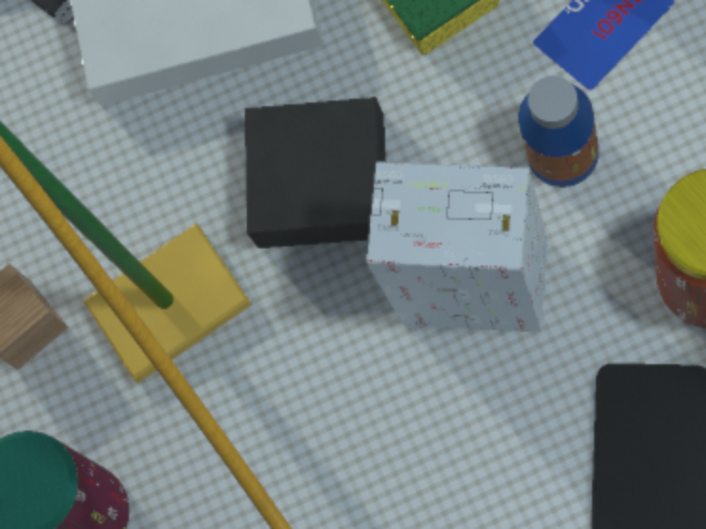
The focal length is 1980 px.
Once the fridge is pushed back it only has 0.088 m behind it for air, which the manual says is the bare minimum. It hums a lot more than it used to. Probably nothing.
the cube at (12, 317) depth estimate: 1.294 m
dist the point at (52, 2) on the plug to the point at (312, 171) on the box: 0.242 m
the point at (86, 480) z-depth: 1.198 m
